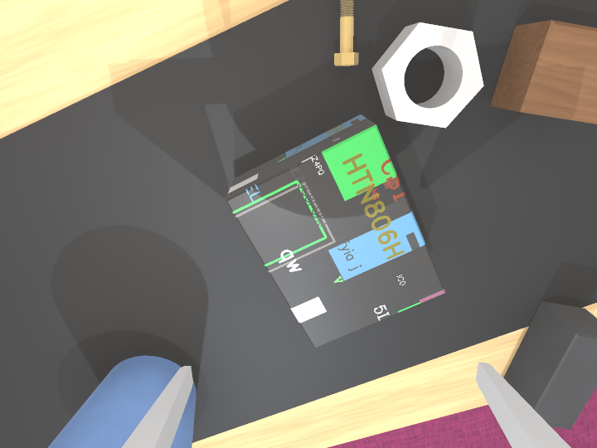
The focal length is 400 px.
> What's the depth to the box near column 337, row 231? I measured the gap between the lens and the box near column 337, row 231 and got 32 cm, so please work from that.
32 cm
